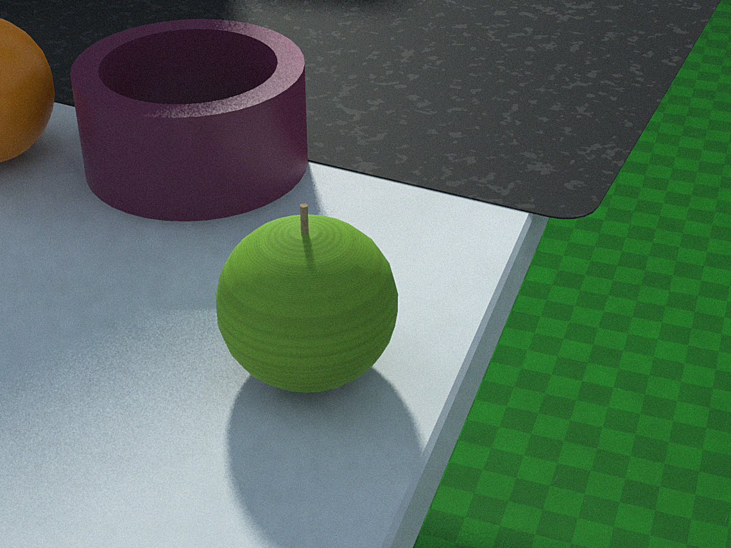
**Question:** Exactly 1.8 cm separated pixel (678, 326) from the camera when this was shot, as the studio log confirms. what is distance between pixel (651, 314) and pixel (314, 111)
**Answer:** They're about 1.332 metres apart.

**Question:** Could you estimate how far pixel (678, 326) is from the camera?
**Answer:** 1.8 cm can't be right. It looks like about 1.798 metres.

